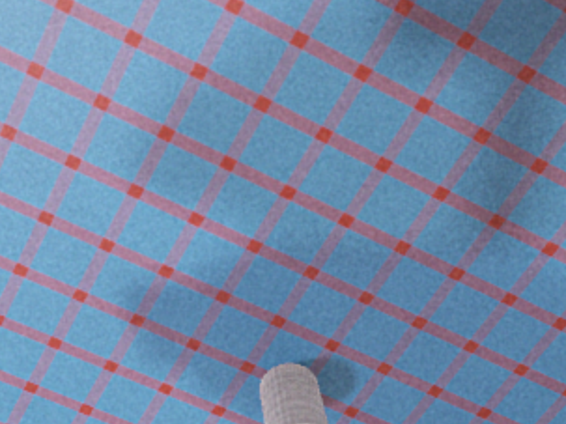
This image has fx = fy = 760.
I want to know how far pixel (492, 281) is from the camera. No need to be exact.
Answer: 0.22 metres.
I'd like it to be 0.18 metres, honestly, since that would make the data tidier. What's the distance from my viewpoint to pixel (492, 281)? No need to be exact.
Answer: 0.22 metres.
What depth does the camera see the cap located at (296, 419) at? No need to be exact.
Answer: 0.2 metres.
